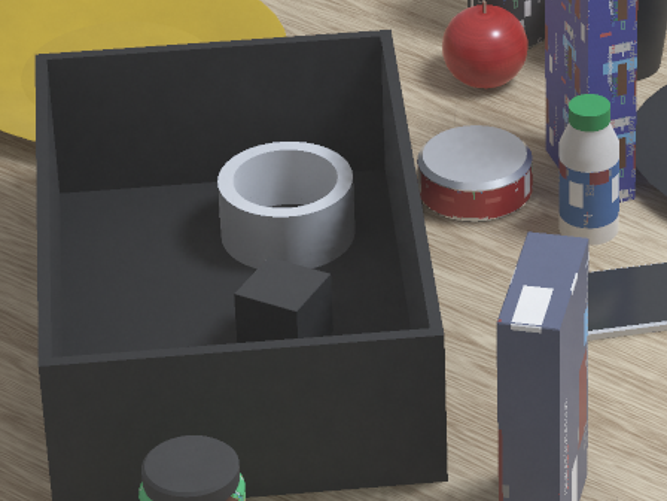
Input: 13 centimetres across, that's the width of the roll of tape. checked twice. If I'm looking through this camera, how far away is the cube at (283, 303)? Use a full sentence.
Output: Relative to the camera, the cube at (283, 303) sits at a depth of 320 centimetres.
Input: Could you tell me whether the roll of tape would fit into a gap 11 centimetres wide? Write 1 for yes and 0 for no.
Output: 0
